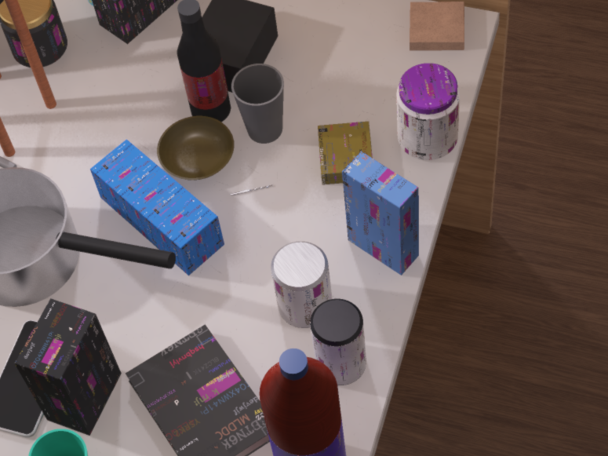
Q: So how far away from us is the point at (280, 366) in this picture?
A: 144 centimeters
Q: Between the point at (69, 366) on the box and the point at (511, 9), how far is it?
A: 163 centimeters
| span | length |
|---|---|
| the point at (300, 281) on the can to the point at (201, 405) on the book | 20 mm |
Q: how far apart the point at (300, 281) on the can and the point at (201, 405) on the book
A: It looks closer to 20 centimeters, so I'd double-check that 20 mm.
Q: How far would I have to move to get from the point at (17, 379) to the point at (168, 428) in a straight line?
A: 22 centimeters
